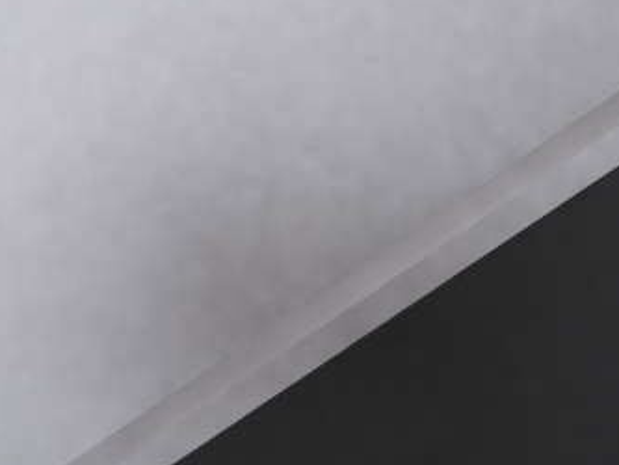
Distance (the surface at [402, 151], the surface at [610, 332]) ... 0.042 m
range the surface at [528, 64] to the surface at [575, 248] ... 0.028 m
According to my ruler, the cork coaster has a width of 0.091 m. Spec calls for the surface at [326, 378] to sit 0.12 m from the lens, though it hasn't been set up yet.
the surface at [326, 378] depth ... 0.11 m
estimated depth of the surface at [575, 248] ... 0.111 m
